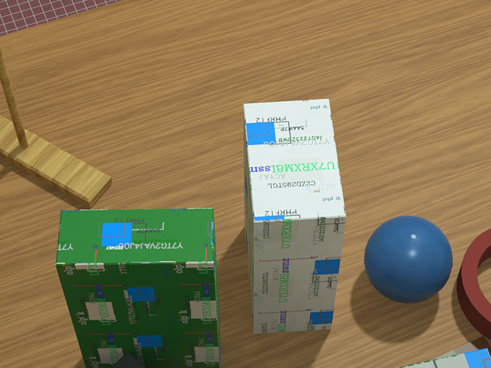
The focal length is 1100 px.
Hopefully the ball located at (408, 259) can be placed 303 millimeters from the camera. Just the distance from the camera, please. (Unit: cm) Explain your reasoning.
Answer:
Physical size ≈ 6.5 cm
Edge pixels: (365, 246), (450, 272)
Size in pixels = √((450 - 365)² + (272 - 246)²) = 89 px
Distance = focal length × physical size / size in pixels = 1100 × 6.5 / 89 = 80.3 cm
